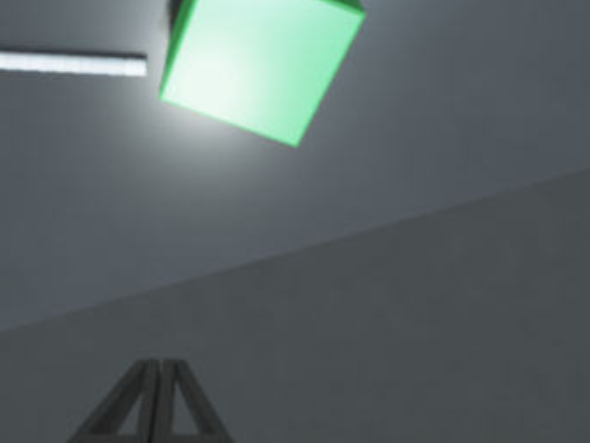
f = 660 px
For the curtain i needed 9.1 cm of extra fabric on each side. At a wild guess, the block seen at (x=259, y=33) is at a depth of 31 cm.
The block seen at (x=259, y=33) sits 24.8 cm from the camera.
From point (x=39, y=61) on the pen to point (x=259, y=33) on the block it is 12.1 cm.
